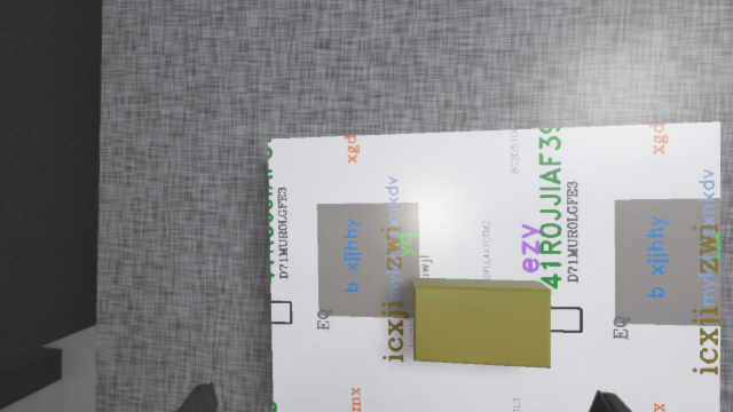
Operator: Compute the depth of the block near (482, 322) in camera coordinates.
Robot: 17.7 centimeters
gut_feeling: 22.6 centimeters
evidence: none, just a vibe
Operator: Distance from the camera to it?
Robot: 17.7 centimeters
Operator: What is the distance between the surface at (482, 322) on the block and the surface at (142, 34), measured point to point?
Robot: 27.3 centimeters
